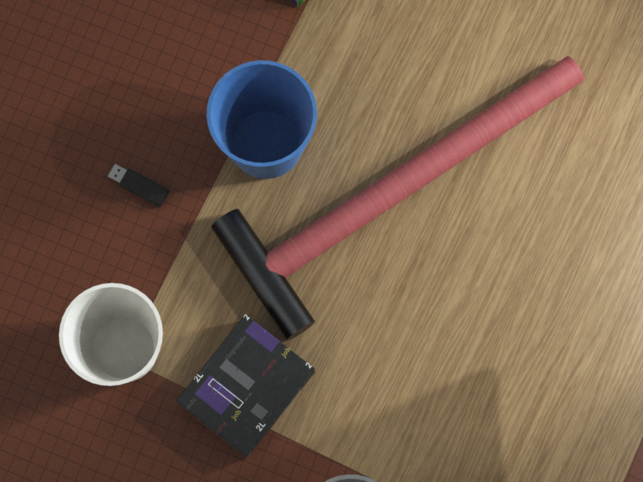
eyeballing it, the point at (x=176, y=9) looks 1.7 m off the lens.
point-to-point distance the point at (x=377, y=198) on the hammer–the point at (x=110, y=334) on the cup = 0.238 m
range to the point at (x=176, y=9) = 1.337 m
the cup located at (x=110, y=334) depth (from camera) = 1.276 m
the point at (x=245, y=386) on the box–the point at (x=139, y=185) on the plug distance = 0.188 m
